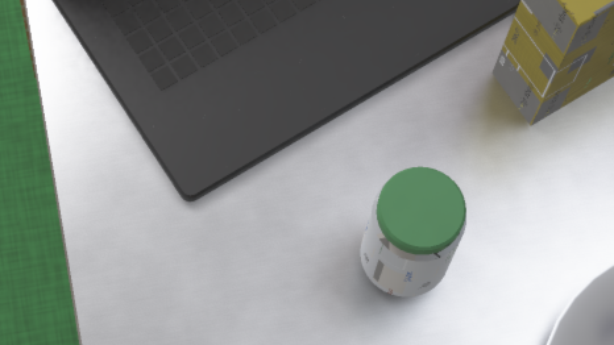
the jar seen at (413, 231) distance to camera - 1.36 metres.
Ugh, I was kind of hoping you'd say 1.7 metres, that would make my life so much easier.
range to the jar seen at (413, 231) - 1.36 metres.
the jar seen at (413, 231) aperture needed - 0.07 metres.
